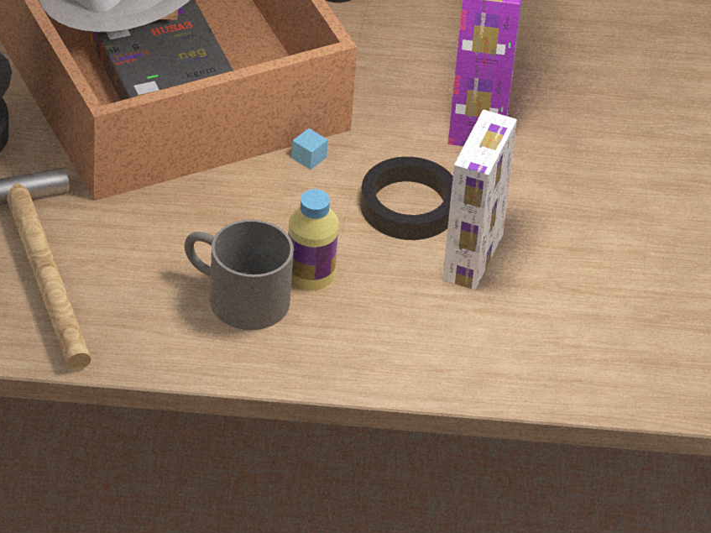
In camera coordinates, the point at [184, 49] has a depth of 376 cm.
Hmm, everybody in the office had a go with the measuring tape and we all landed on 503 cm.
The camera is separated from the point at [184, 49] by 503 cm.
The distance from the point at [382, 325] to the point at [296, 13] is 56 cm.
